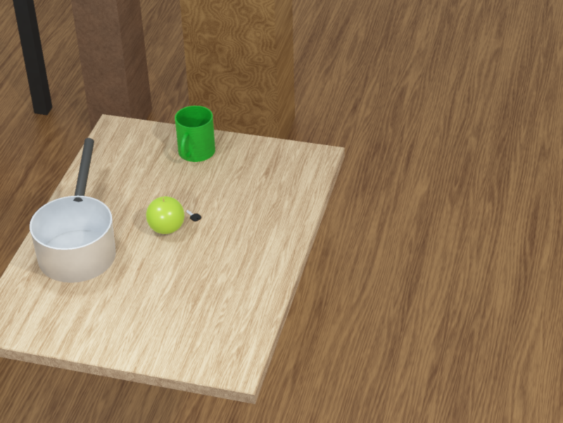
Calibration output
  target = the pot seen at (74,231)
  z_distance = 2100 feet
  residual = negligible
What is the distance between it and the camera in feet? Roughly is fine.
I think there's been a mix-up: it looks like 9 feet, not 2100 feet.
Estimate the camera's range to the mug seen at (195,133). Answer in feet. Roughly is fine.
9 feet
